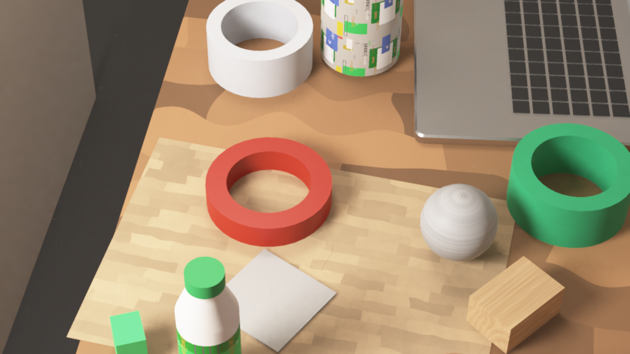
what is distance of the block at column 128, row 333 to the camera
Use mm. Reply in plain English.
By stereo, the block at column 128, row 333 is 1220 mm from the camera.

The block at column 128, row 333 sits 1220 mm from the camera.

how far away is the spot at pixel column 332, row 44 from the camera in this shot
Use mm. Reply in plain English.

In camera coordinates, the spot at pixel column 332, row 44 has a depth of 1499 mm.

